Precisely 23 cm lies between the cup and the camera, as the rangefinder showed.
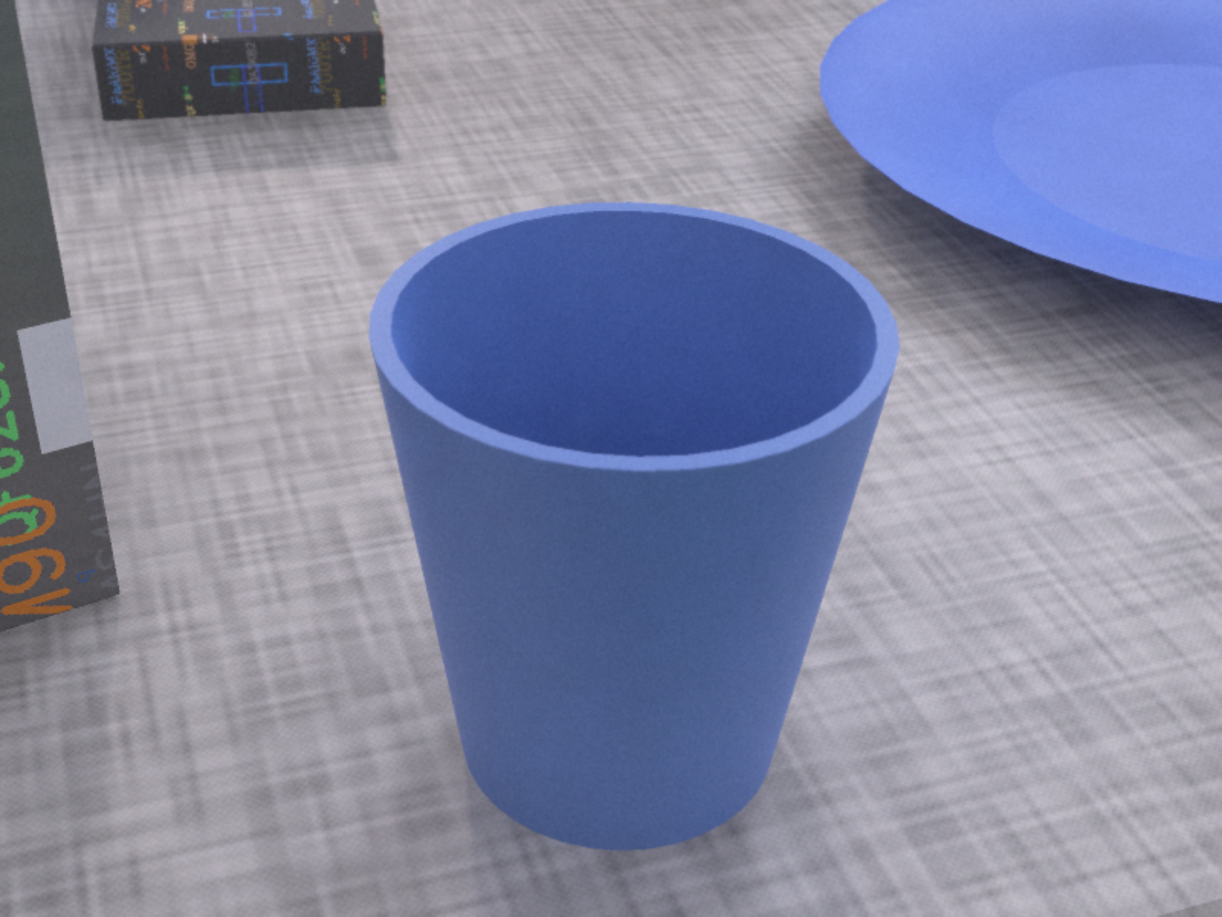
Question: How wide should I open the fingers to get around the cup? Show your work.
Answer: Depth = 23.0 cm (given)
Edges: (395, 448), (825, 583)
Span in pixels = √((825 − 395)² + (583 − 448)²) = 451 px
Focal length ≈ 1690 px
Actual span = depth × span in pixels / focal length = 23.0 × 451 / 1690 = 6.1 cm
